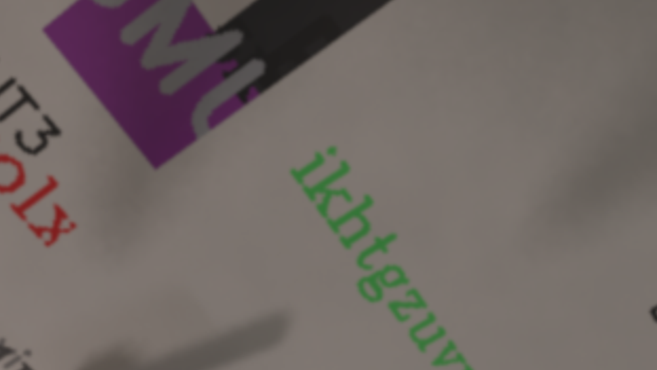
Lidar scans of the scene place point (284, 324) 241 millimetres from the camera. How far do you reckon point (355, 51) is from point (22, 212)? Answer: Around 117 millimetres.
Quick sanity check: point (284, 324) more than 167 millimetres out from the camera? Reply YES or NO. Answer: YES.
